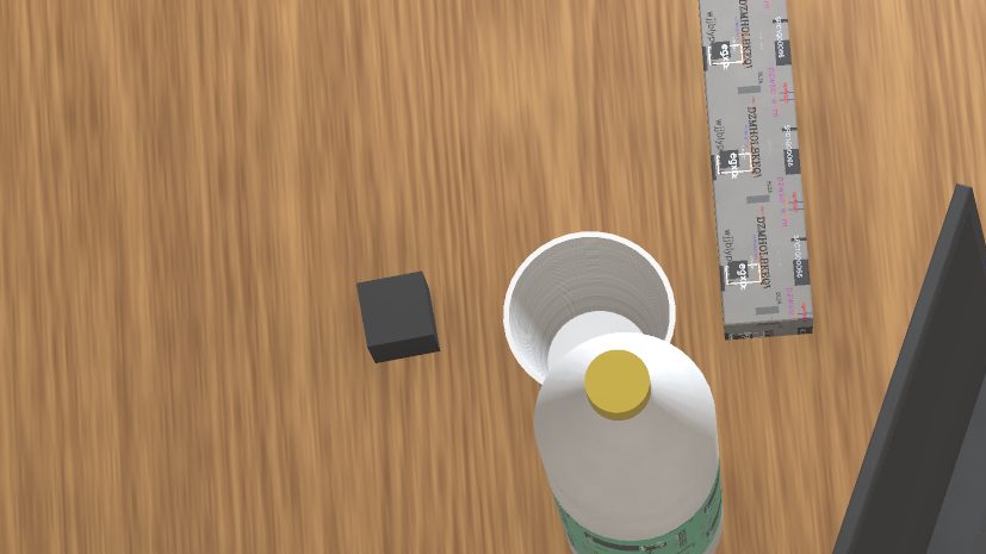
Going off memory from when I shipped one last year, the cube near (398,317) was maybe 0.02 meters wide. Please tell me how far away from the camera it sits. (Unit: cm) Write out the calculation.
Real span ≈ 3.8 cm
Edge pixels: (364, 323), (432, 310)
Apparent span = sqrt((432 - 364)^2 + (323 - 310)^2) = 69 px
Focal length ≈ 3170 px
Distance = focal length * real span / apparent span = 3170 * 3.8 / 69 = 174.6 cm
